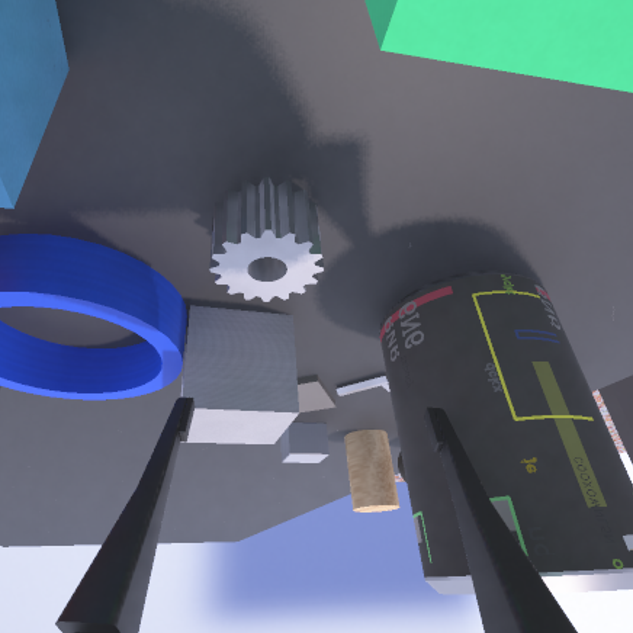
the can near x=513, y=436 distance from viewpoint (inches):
6
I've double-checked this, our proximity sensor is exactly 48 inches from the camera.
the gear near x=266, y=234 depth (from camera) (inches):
5
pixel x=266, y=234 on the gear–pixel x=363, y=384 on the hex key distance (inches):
6
